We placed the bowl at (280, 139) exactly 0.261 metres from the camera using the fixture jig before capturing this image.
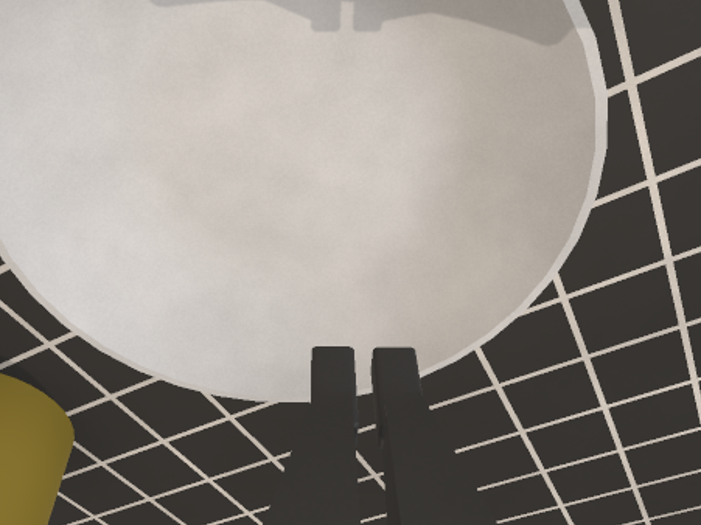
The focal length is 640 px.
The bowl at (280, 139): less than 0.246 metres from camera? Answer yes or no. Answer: No.
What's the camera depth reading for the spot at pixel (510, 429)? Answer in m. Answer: 0.402 metres from the camera.
